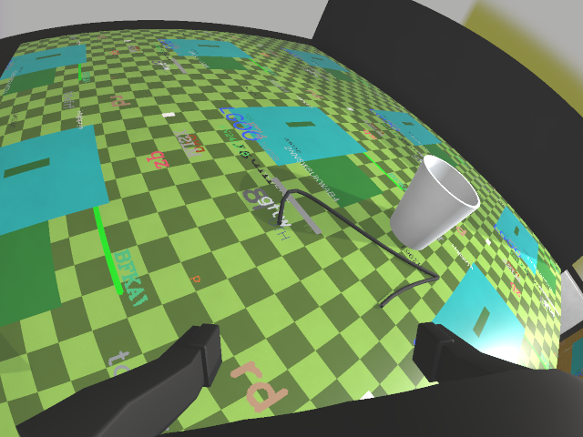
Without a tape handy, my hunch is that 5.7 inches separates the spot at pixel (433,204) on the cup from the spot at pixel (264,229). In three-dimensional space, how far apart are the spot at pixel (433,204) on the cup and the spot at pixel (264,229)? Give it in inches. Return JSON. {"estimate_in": 5.9}
